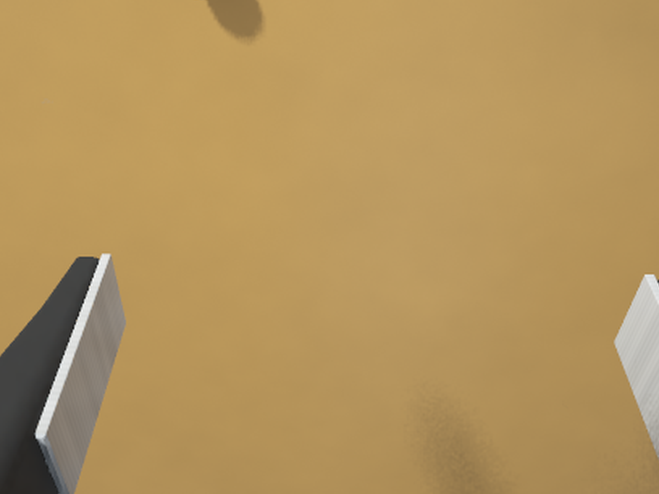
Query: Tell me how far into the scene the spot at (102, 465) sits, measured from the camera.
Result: Depth: 15.5 inches.
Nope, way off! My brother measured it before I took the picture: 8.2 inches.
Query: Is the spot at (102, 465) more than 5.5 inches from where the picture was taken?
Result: yep
